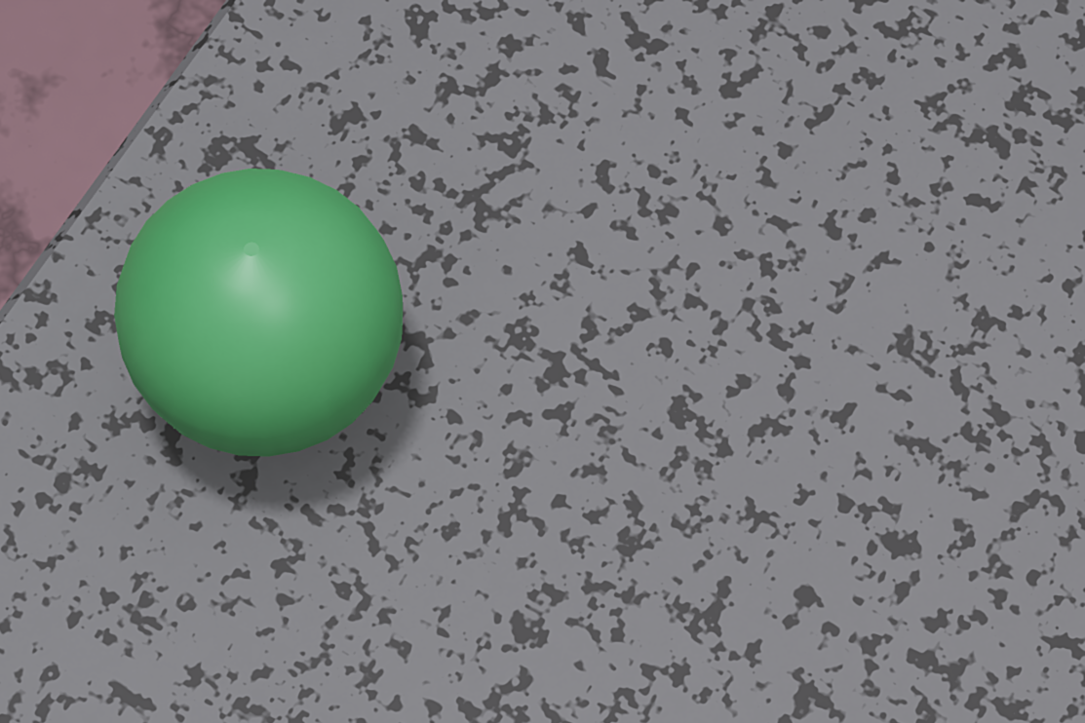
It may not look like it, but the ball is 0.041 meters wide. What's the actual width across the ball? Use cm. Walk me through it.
Physical size ≈ 4.1 cm (as stated)
So the width is 4.1 cm.
